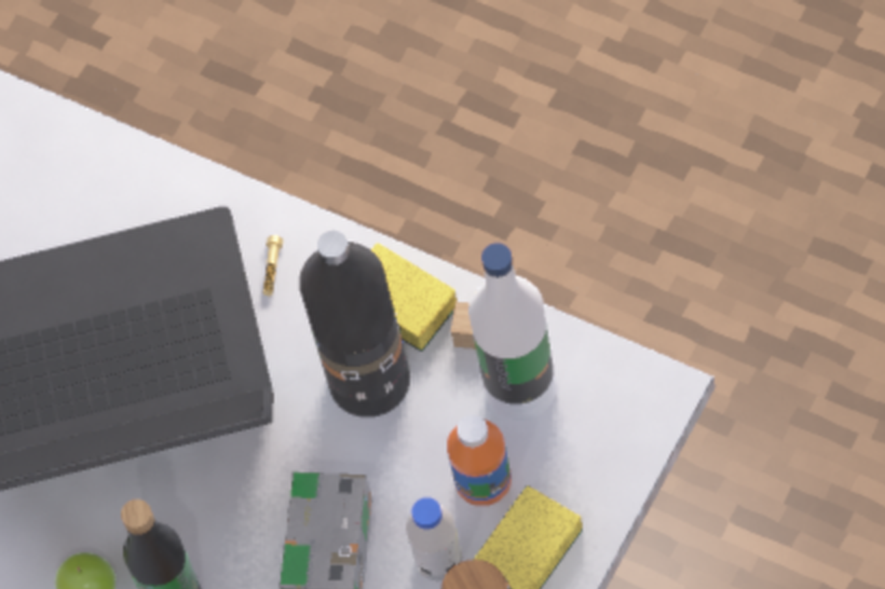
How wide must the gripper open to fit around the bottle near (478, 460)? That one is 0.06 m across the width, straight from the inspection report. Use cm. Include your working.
True span ≈ 6.0 cm (your figure)
Answer: 6.0 cm
